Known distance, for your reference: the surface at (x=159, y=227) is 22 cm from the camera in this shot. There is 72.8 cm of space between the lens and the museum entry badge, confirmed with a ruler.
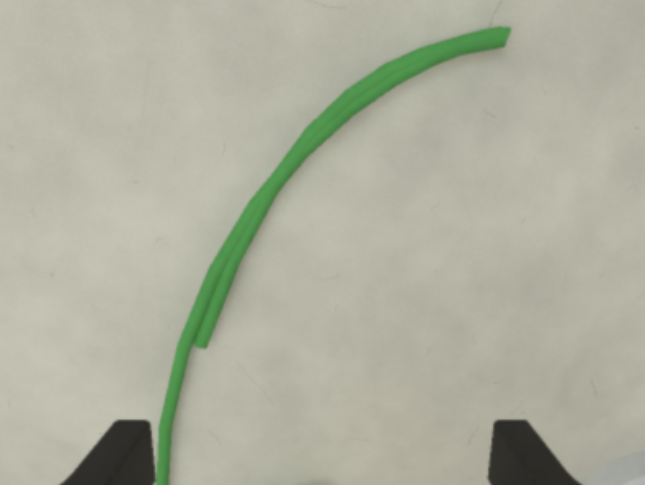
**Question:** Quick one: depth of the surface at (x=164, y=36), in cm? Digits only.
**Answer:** 19.4

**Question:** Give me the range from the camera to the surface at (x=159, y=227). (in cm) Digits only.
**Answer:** 22

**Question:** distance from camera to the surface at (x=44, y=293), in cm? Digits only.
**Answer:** 22.8

